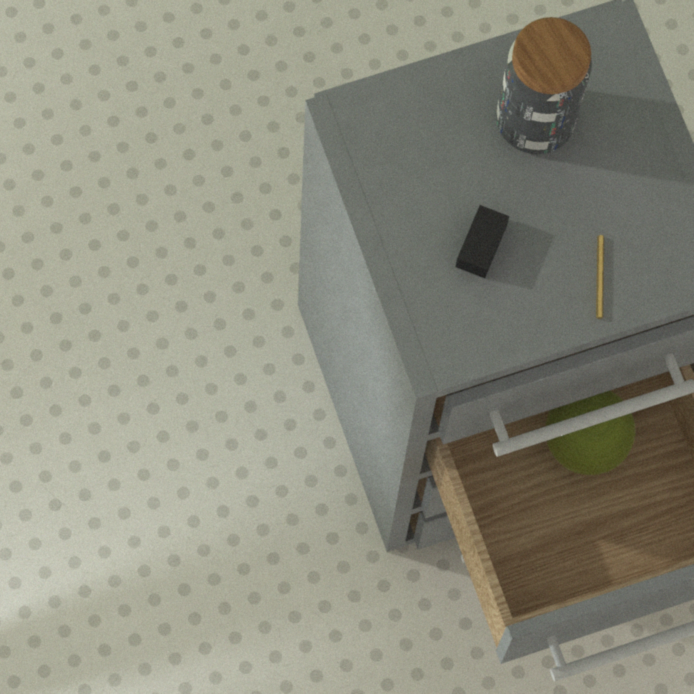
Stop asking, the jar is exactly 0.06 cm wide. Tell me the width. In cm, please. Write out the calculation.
0.06 cm can't be right, so I'll go by the picture.
Distance ≈ 195.7 cm
Endpoints: (504, 75), (583, 95)
Size in pixels = √((583 - 504)² + (95 - 75)²) = 81 px
Focal length ≈ 2580 px
True size = distance × size in pixels / focal length = 195.7 × 81 / 2580 = 6.1 cm
